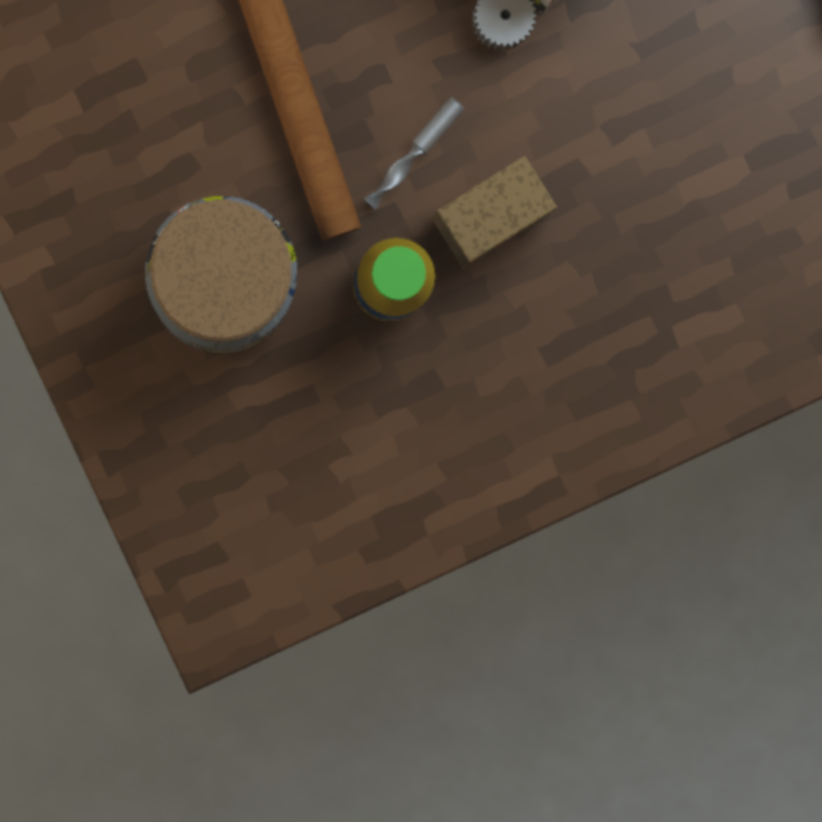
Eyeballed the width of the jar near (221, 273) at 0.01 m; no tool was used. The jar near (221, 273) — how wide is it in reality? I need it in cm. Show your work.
Depth ≈ 174.5 cm
Endpoints: (146, 274), (296, 274)
Size in pixels = 296 - 146 = 150 px
Focal length ≈ 3060 px
Actual size = depth · size in pixels / focal length = 174.5 · 150 / 3060 = 8.6 cm
